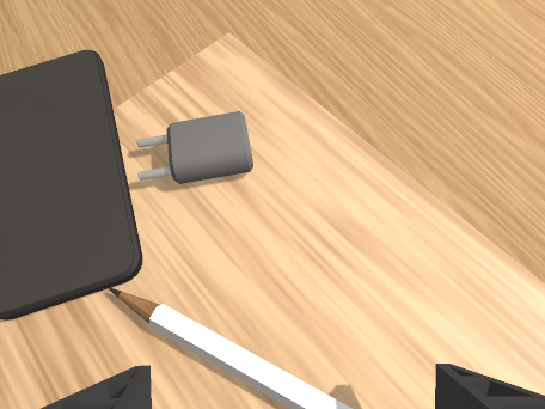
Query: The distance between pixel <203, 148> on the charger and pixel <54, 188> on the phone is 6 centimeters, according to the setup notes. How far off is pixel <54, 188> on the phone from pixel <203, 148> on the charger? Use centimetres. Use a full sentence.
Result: The vector from pixel <203, 148> on the charger to pixel <54, 188> on the phone has a length of 6 centimeters.
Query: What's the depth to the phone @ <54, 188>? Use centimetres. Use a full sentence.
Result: The camera is separated from the phone @ <54, 188> by 14 centimeters.
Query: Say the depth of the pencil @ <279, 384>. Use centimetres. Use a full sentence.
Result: The range from the camera to the pencil @ <279, 384> is 11 centimeters.
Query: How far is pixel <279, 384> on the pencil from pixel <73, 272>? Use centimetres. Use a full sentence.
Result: Between pixel <279, 384> on the pencil and pixel <73, 272>, the distance is 8 centimeters.
